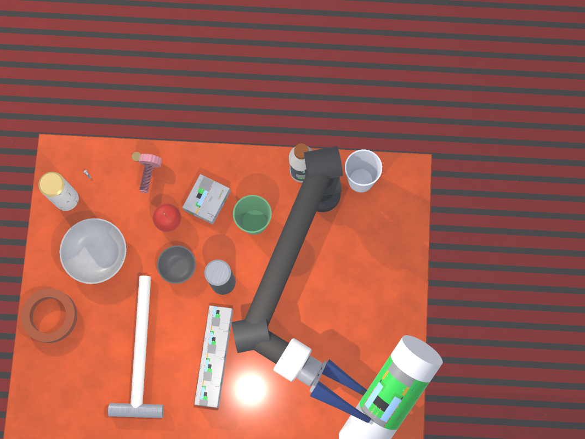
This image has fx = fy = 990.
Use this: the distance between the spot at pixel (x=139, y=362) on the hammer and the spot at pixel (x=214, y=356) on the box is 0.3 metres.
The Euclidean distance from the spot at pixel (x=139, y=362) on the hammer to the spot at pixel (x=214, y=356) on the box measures 0.3 metres.
